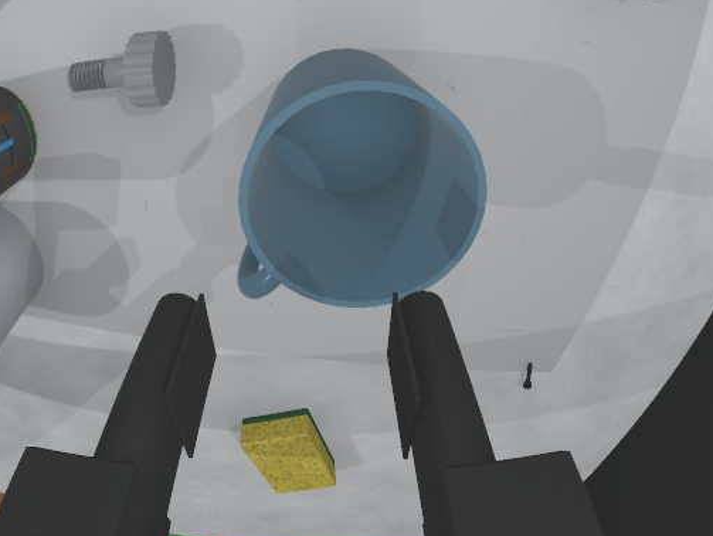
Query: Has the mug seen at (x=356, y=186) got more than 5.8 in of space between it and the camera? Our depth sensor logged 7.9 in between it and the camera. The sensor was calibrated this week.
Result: Yes
